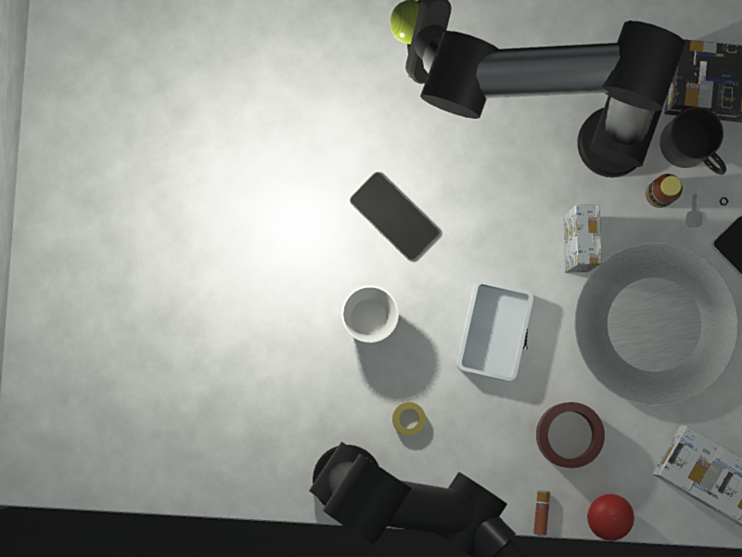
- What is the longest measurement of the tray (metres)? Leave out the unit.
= 0.15
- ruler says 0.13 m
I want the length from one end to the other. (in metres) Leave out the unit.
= 0.13
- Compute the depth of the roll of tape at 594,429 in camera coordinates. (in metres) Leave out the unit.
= 2.73
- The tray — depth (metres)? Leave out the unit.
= 2.78
